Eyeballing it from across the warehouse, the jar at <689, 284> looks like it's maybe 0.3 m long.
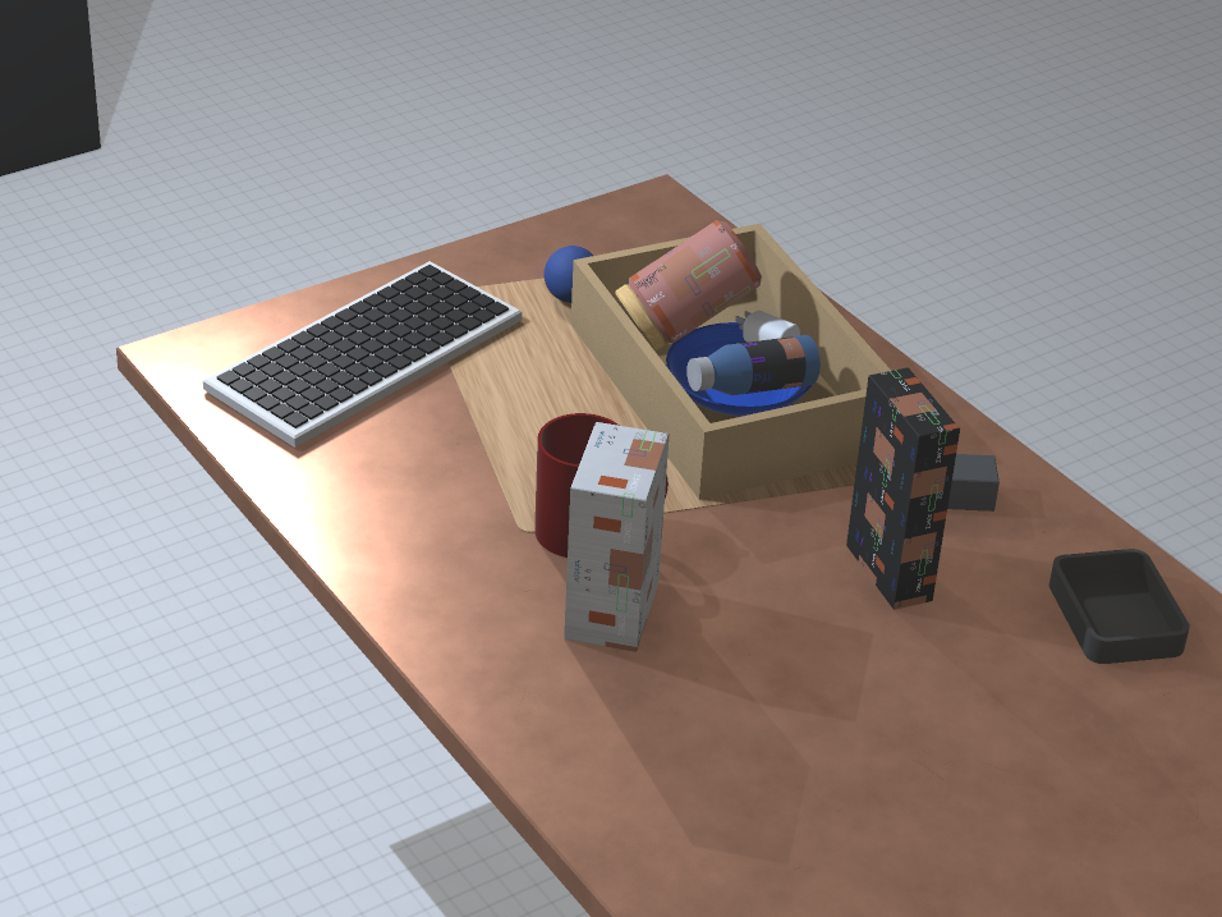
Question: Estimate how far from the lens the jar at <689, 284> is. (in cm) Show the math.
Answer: Real size ≈ 12.2 cm
Endpoints: (634, 322), (744, 248)
Size in the image = √((744 - 634)² + (322 - 248)²) = 133 px
Focal length ≈ 2450 px
Distance from the camera = focal length · real size / size in the image = 2450 · 12.2 / 133 = 224.7 cm
